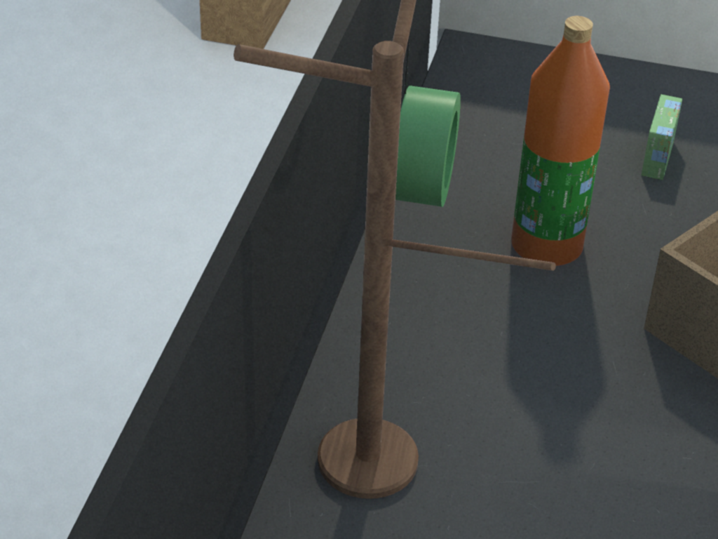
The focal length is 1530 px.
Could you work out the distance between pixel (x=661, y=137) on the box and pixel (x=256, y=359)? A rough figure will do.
Around 0.7 m.
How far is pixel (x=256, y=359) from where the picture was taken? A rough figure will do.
Around 1.5 m.
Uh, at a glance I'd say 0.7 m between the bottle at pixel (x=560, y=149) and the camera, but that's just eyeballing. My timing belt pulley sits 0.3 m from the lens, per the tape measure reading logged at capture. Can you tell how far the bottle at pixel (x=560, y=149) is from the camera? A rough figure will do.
Around 1.7 m.
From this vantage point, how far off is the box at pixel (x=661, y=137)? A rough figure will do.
Around 1.9 m.
